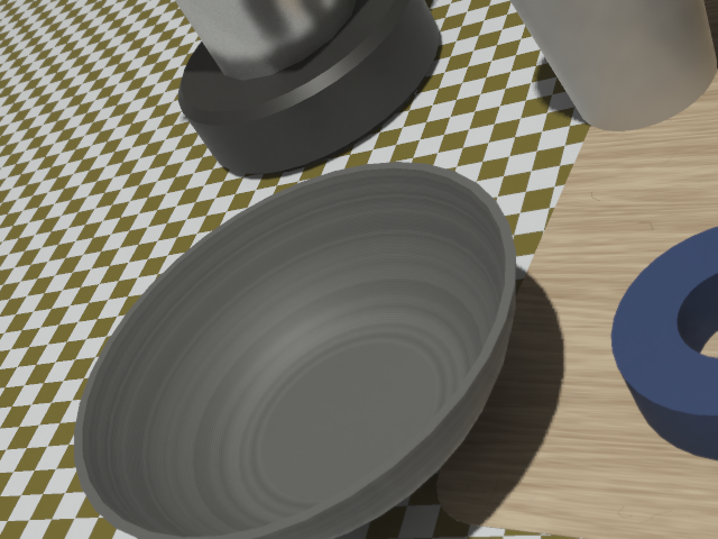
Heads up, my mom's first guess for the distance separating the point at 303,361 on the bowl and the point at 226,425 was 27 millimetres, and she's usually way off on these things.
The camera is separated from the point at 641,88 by 405 millimetres.
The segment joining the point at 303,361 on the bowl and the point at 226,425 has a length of 33 millimetres.
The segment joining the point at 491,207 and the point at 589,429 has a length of 69 millimetres.
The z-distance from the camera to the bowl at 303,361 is 407 millimetres.
